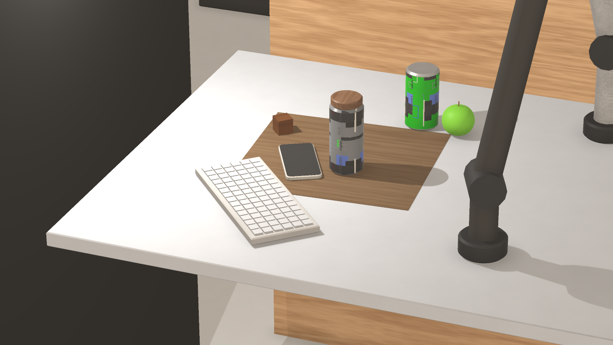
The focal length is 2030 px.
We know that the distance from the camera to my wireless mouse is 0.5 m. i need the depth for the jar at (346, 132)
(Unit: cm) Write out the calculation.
Real size: about 16.0 cm
Edges: (346, 90), (346, 174)
Size in pixels = 174 - 90 = 84 px
Distance = focal length * real size / size in pixels = 2030 * 16.0 / 84 = 386.7 cm
